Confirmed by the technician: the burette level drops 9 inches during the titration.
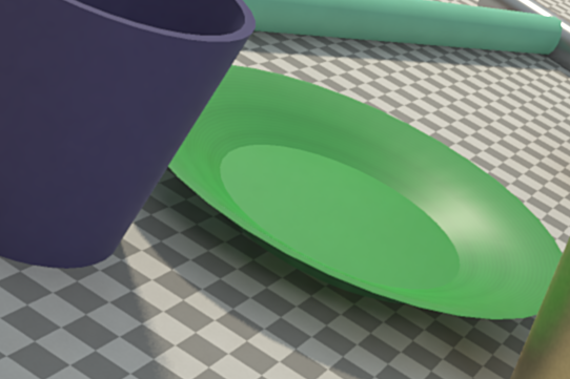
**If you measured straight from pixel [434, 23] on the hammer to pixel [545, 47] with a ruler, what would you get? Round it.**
5 inches

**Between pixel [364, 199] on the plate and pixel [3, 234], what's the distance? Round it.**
6 inches

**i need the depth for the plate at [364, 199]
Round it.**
18 inches

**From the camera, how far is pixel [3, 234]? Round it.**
13 inches

